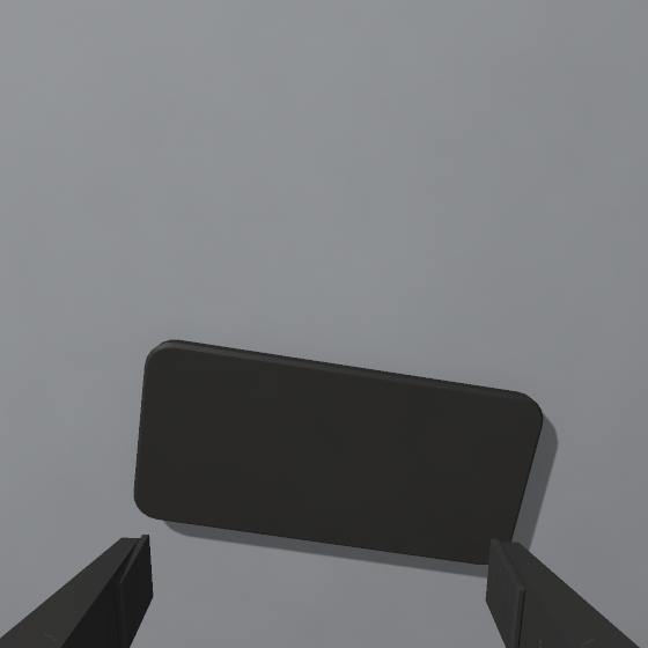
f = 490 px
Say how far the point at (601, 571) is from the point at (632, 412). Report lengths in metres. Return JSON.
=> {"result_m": 0.074}
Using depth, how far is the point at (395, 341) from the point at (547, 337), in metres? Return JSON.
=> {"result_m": 0.06}
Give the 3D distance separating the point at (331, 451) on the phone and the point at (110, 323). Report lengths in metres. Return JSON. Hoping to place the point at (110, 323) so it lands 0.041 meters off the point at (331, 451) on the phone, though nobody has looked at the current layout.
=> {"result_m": 0.101}
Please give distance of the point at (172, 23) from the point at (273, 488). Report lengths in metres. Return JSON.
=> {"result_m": 0.176}
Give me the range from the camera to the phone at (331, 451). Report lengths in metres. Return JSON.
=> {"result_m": 0.193}
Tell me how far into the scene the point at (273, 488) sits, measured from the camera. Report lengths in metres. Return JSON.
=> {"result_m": 0.196}
